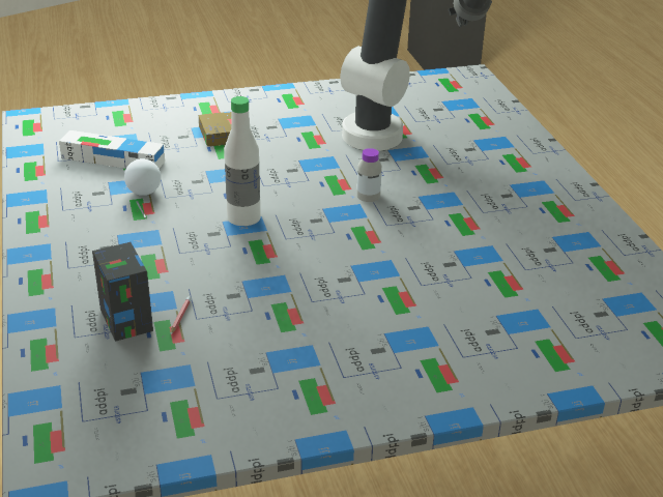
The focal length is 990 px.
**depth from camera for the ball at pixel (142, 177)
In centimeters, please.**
180

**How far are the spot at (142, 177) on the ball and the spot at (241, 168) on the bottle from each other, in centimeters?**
21

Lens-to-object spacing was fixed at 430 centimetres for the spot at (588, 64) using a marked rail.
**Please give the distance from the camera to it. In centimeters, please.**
430

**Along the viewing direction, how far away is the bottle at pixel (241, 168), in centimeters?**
168

